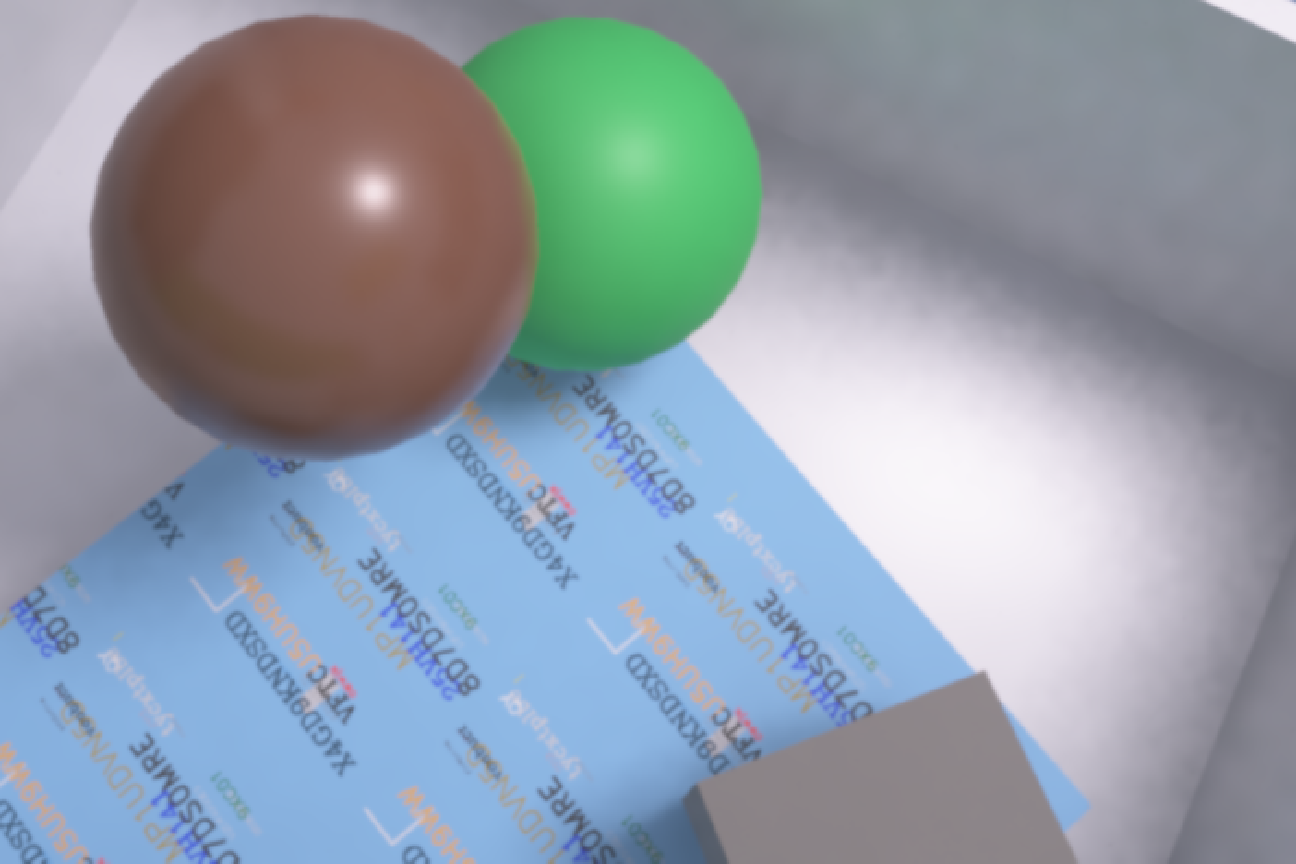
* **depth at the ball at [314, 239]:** 20.7 cm
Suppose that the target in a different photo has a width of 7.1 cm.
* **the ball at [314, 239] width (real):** 6.5 cm
